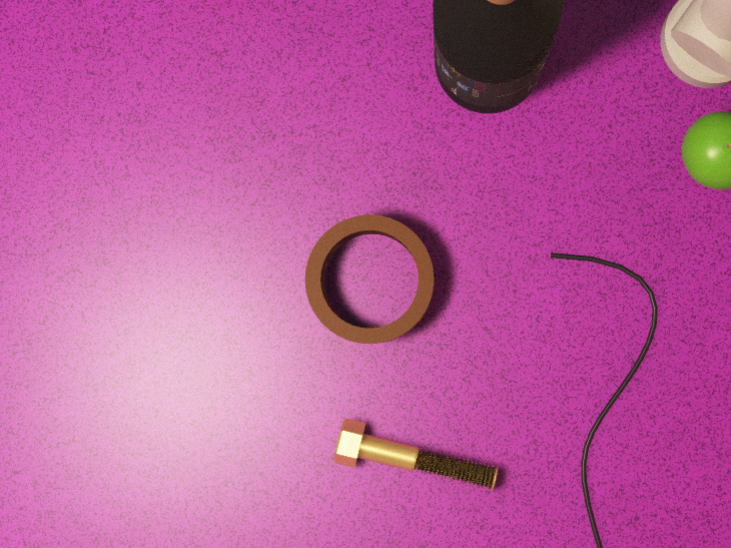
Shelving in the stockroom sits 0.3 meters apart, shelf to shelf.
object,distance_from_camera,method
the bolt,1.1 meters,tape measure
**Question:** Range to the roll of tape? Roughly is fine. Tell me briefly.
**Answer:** That's 1.1 meters.

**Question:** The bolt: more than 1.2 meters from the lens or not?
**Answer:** no

